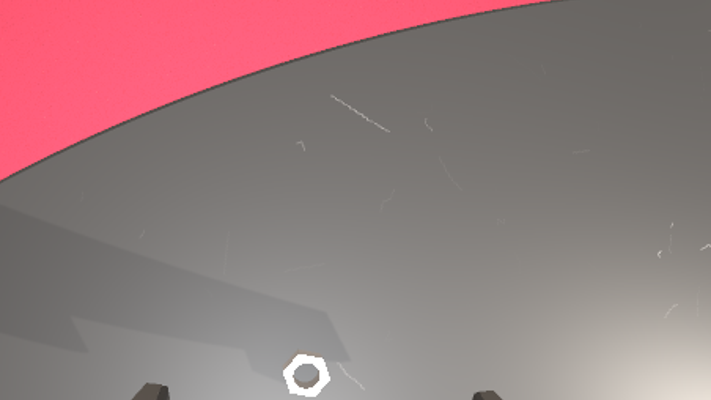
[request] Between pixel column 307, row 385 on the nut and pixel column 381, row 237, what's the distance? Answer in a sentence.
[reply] The 3D distance between pixel column 307, row 385 on the nut and pixel column 381, row 237 comes to 5.3 centimeters.
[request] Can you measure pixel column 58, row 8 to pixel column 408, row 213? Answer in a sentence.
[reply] A string stretched from pixel column 58, row 8 to pixel column 408, row 213 would measure 135.2 centimeters.
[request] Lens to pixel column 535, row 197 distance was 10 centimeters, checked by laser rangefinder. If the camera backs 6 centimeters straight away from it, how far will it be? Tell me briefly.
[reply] That comes to 16 centimeters.
